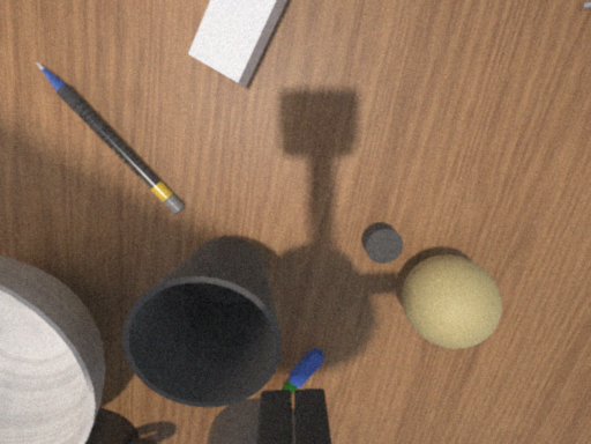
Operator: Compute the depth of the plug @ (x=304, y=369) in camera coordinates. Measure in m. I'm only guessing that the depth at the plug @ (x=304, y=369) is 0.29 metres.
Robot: Its depth is about 0.25 metres.
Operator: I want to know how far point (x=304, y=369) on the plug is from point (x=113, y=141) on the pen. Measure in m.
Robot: About 0.201 metres, straight-line.
